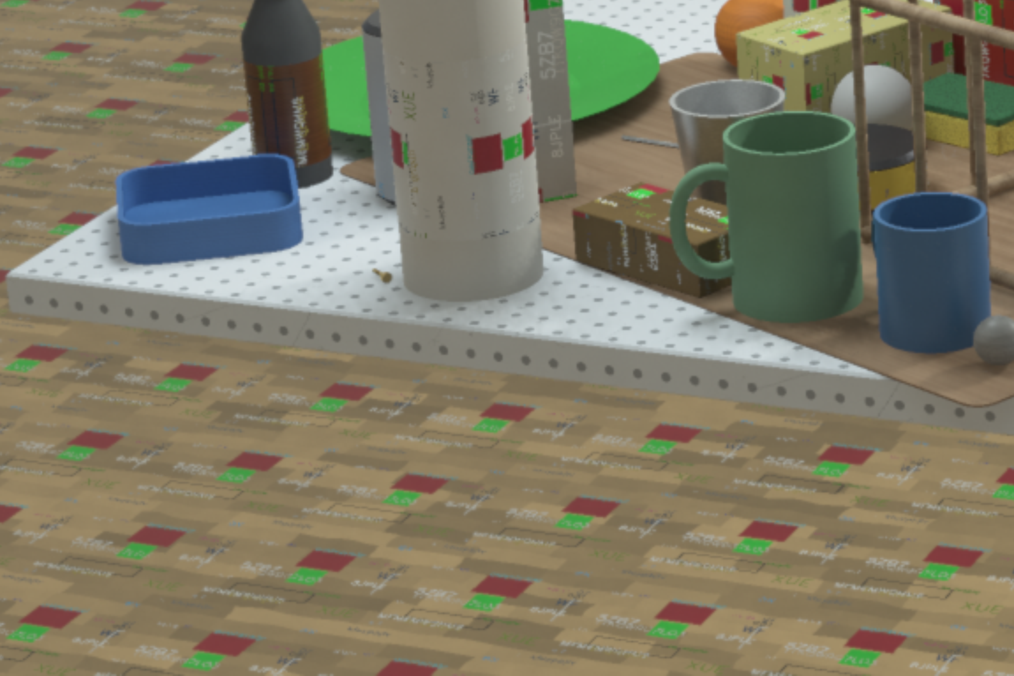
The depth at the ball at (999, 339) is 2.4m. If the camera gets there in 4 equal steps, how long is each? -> 0.6m.
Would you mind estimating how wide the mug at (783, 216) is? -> 0.11m.
